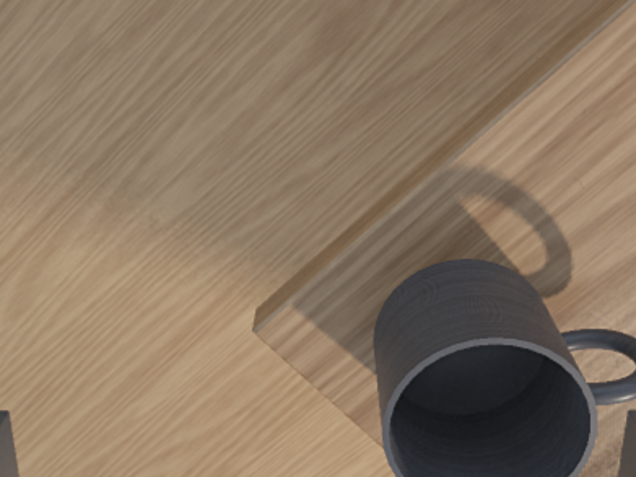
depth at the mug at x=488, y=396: 43.2 centimetres.
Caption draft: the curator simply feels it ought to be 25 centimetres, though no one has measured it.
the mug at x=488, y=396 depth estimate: 43.2 centimetres.
